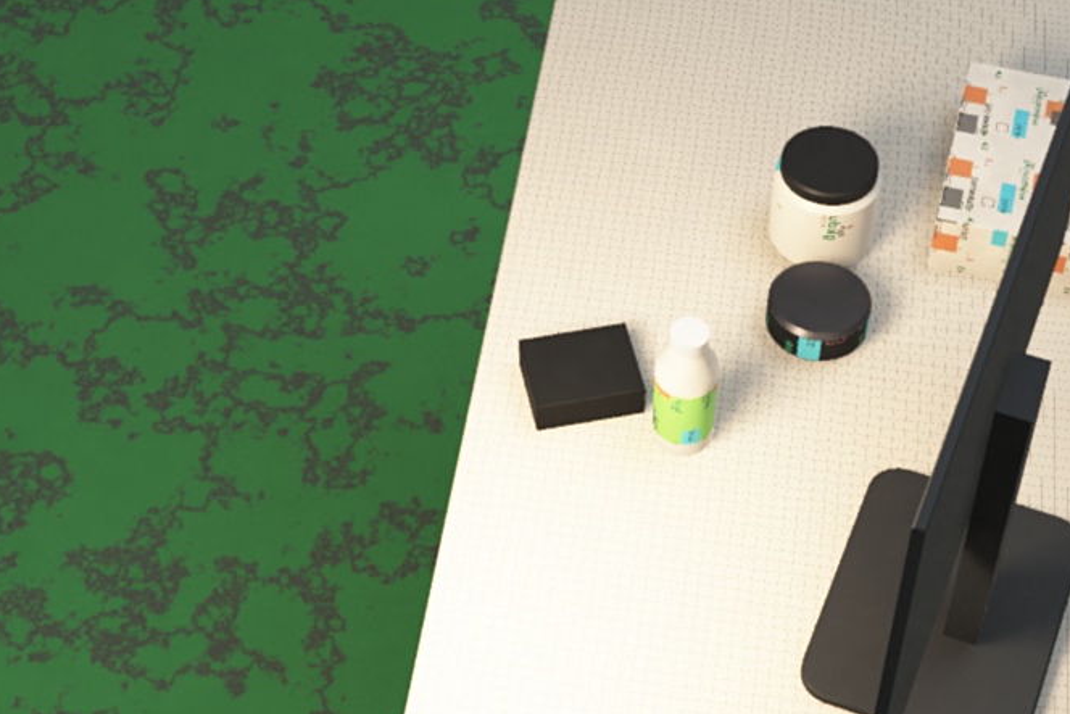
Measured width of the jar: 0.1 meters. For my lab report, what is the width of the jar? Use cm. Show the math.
Actual span ≈ 10.0 cm (from the question)
Answer: 10.0 cm
